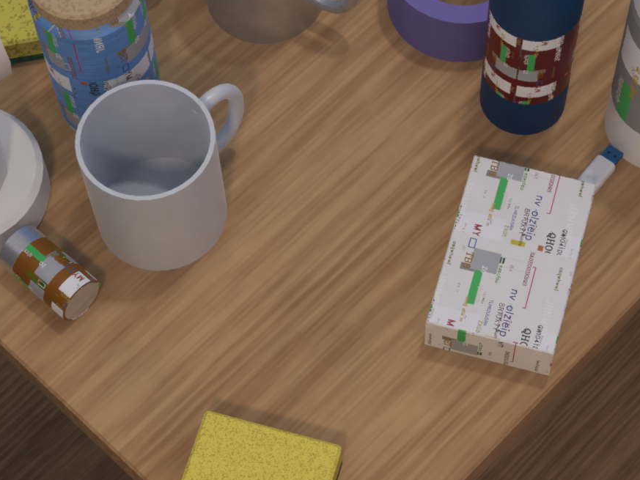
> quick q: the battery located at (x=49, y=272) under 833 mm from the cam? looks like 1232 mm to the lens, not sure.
No
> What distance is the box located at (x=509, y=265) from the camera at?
The box located at (x=509, y=265) sits about 1109 mm away.
